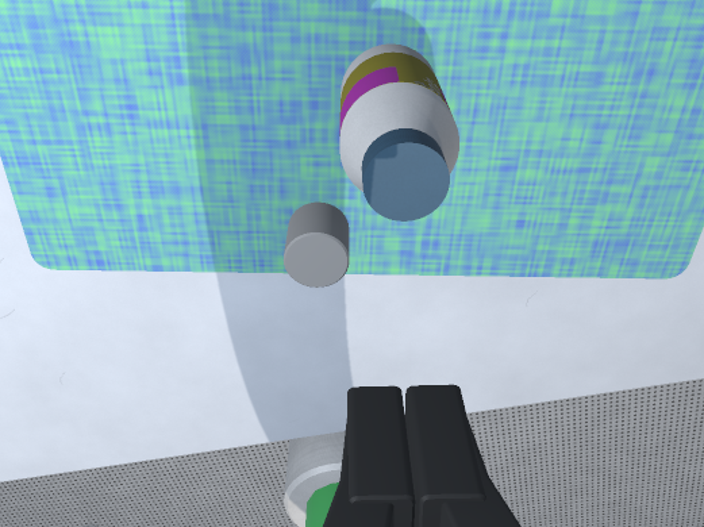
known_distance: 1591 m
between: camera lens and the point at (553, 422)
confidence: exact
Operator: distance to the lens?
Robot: I think there's been a mix-up: it looks like 1591 millimetres, not 1591 m.
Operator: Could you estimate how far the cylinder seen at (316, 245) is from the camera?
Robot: Around 298 millimetres.
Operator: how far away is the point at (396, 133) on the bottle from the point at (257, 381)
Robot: Around 238 millimetres.
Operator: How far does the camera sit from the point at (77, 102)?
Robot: Around 291 millimetres.
